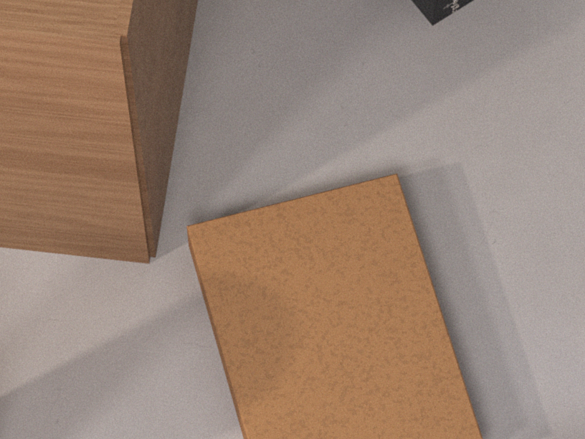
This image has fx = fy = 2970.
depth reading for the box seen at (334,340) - 1.33 m
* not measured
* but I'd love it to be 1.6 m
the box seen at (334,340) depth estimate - 1.33 m
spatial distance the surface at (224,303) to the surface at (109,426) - 0.08 m
